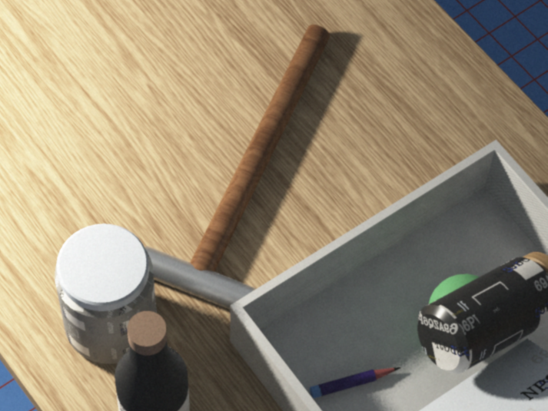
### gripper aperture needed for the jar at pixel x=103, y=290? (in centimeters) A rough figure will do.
8 cm

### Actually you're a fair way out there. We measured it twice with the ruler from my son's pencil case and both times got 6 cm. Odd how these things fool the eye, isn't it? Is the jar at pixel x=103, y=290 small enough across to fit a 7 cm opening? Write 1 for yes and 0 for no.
1

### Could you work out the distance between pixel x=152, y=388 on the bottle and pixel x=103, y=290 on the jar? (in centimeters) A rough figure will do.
9 cm

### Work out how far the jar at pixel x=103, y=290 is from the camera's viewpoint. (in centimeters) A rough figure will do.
104 cm

